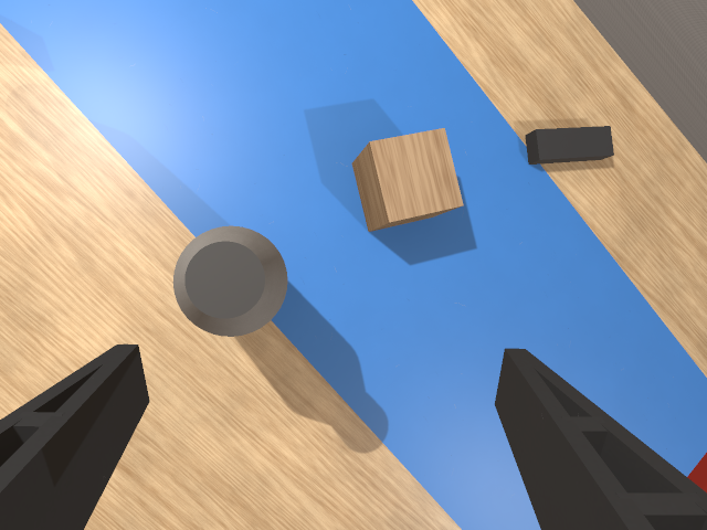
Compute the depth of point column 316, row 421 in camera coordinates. 357 millimetres.
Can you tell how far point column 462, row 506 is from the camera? 378 millimetres.
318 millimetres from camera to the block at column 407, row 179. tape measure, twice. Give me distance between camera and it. 318 millimetres.
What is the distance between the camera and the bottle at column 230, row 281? 175 millimetres.
